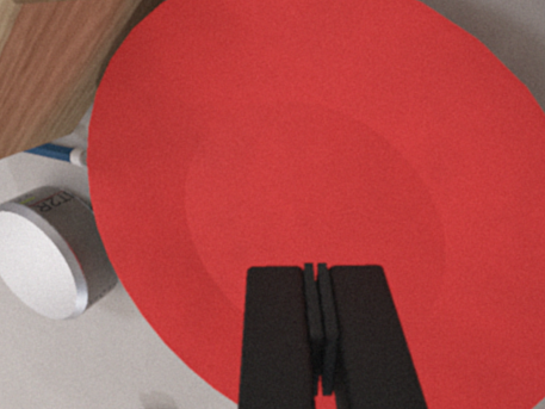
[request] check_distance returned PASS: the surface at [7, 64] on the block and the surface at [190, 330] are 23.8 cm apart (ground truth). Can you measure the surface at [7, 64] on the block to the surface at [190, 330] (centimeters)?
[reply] 23.8
